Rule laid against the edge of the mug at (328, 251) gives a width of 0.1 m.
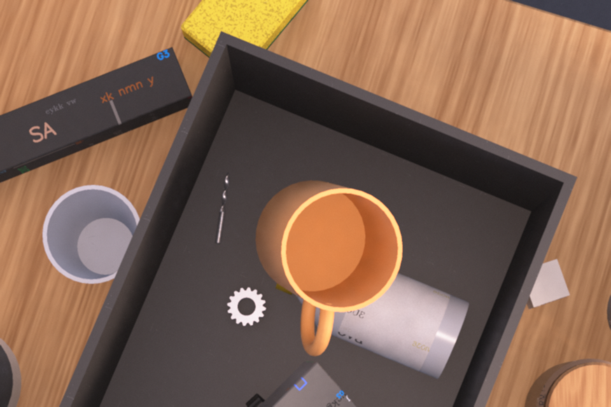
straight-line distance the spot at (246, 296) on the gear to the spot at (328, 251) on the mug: 0.09 m
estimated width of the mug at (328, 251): 0.1 m
